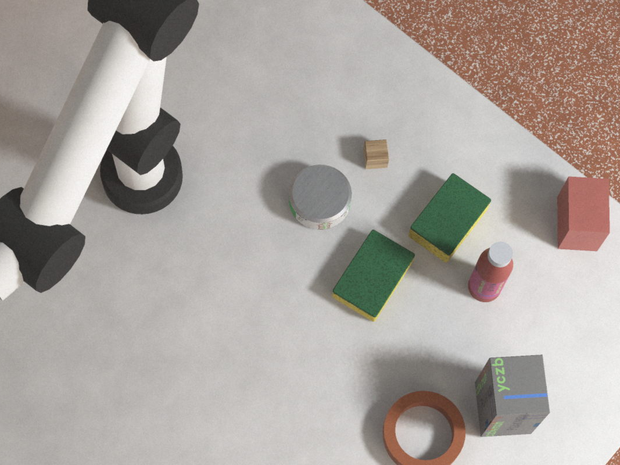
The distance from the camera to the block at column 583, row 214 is 1.84 m.
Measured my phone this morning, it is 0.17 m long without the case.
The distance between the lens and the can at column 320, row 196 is 1.88 m.
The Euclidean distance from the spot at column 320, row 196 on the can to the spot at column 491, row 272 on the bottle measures 0.26 m.
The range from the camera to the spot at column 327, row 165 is 1.9 m.
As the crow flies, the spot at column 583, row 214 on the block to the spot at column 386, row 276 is 0.27 m.
